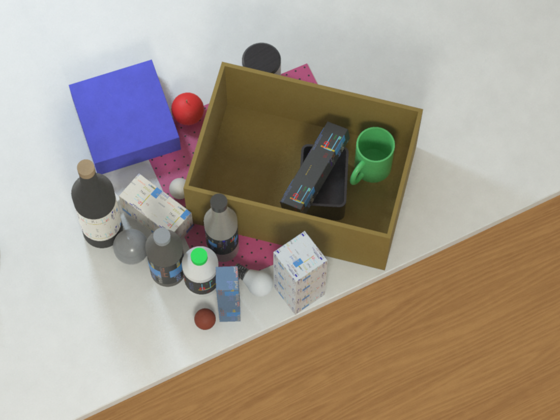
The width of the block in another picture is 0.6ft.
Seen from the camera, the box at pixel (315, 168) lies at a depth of 10.2ft.
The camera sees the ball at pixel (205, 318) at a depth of 10.1ft.
